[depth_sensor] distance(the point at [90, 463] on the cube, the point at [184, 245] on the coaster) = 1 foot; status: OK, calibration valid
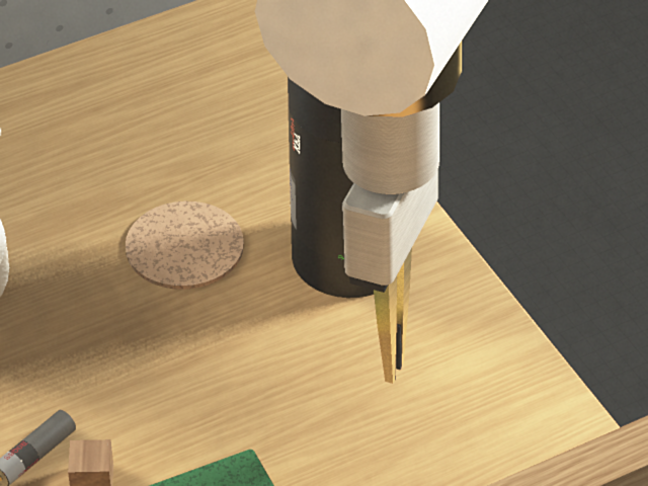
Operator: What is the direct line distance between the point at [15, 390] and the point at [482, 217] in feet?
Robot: It comes to 5.9 feet.
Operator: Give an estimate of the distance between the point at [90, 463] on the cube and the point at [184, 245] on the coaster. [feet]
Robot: 1 foot
